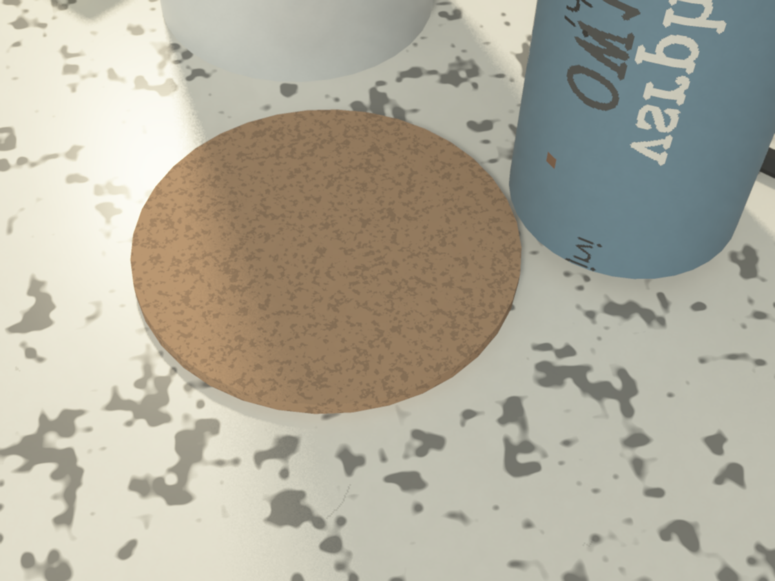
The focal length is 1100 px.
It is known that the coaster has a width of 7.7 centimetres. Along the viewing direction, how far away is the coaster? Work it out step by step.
Real span = 7.7 cm (your figure)
Edge pixels: (130, 261), (520, 261)
Span in pixels = 520 − 130 = 390 px
Distance from the camera = focal length × real span ÷ span in pixels = 1100 × 7.7 ÷ 390 = 21.7 cm
